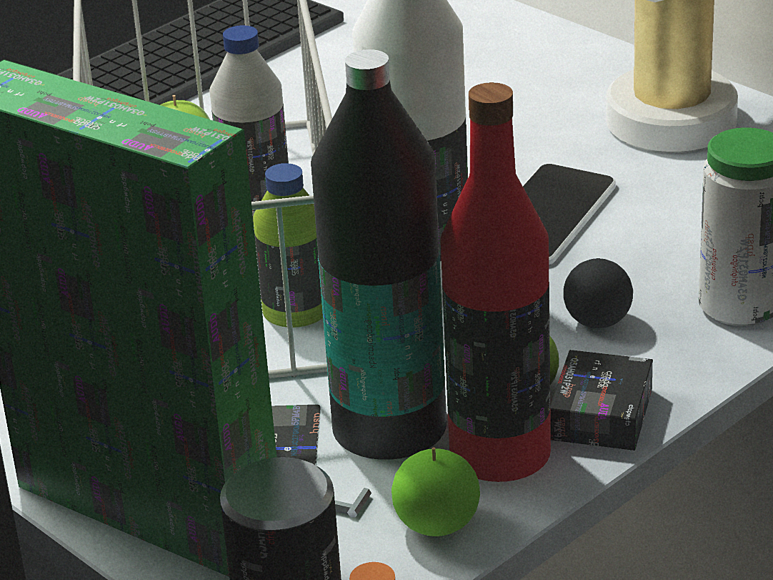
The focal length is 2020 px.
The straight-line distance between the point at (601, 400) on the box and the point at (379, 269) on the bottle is 0.21 metres.
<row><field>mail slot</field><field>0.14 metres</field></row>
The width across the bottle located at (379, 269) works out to 0.09 metres.
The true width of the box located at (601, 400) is 0.07 metres.
